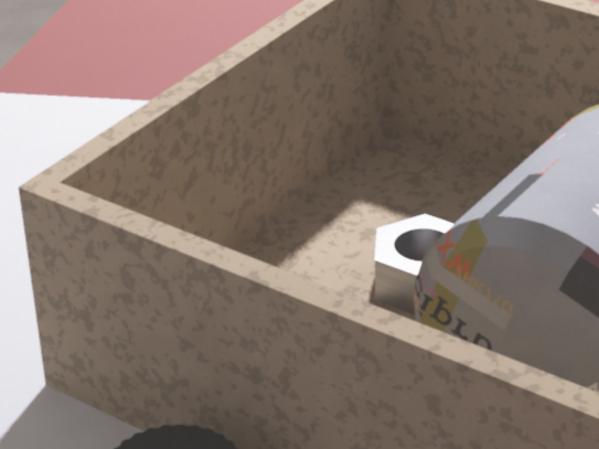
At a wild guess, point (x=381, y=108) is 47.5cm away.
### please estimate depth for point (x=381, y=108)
65.7cm

